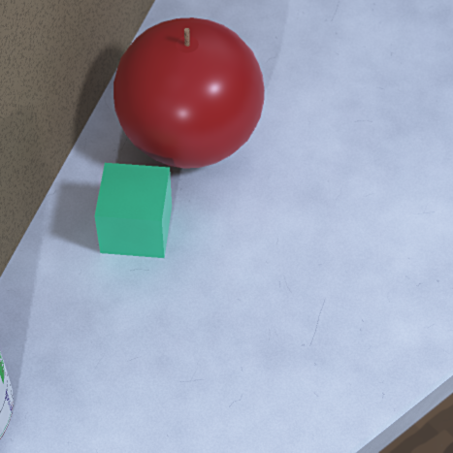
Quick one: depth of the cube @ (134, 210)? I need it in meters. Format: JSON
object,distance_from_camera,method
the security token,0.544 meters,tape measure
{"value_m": 0.557}
